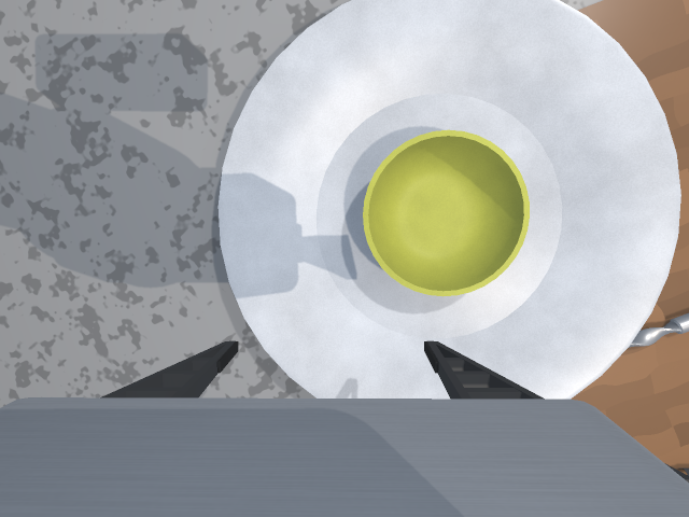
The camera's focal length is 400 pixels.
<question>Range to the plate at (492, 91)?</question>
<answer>229 millimetres.</answer>
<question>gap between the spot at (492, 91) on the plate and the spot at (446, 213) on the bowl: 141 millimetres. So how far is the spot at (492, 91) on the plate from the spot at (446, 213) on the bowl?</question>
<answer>141 millimetres.</answer>
